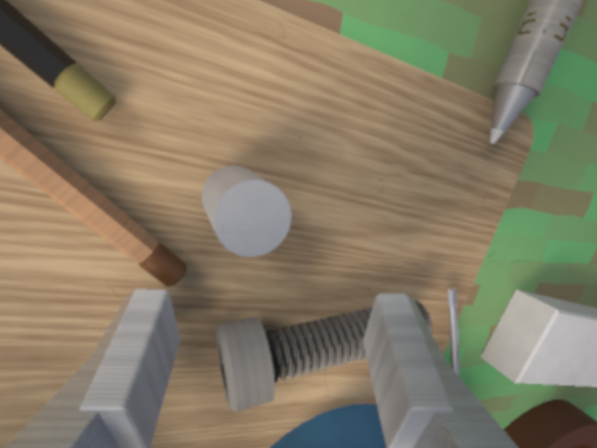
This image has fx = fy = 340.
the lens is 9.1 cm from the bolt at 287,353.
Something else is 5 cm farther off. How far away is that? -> 14.1 cm.
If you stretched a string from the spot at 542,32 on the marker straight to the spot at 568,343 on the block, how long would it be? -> 11.7 cm.
